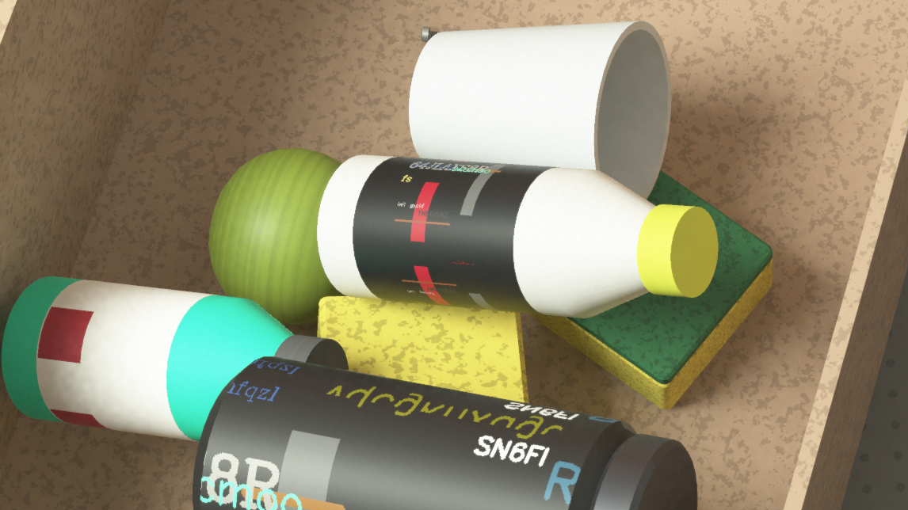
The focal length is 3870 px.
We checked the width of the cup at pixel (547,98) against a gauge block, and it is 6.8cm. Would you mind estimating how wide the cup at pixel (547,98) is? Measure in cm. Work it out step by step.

Real span = 6.8 cm (from the question)
So the width is 6.8 cm.
